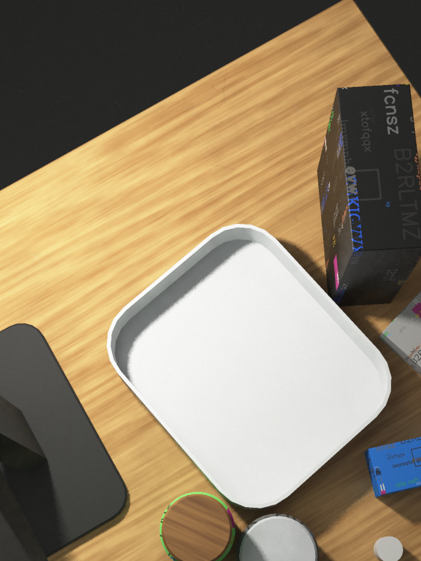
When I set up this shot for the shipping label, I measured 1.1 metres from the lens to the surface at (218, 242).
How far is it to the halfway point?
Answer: 0.55 metres.
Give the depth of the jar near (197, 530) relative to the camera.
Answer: 0.9 metres.
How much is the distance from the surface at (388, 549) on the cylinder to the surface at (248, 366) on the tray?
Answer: 0.22 metres.
